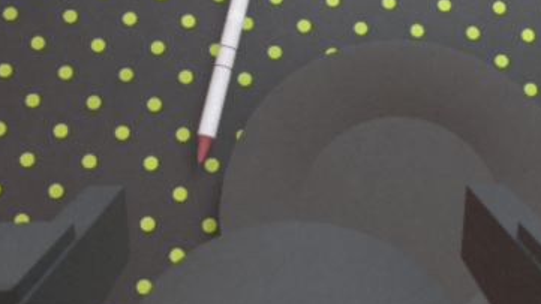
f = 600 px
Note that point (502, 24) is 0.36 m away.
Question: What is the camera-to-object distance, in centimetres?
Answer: 36

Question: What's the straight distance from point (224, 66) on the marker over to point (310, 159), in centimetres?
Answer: 7.1

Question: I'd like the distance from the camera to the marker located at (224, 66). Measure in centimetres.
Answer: 33.9

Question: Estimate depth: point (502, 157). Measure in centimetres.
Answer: 33.8

